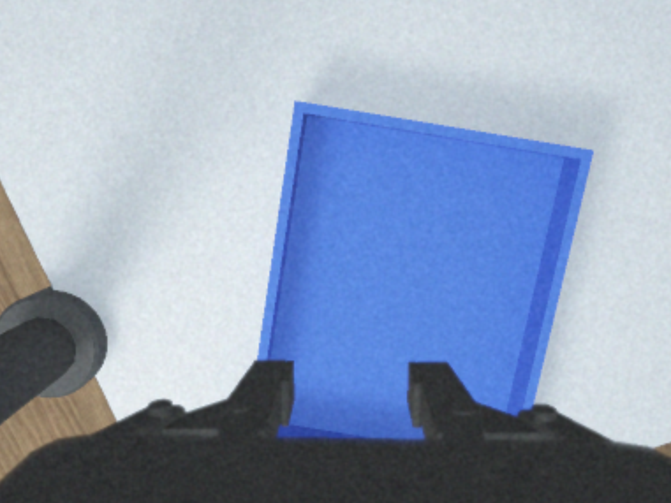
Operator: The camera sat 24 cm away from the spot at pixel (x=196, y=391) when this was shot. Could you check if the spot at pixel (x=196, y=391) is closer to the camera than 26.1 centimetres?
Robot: yes
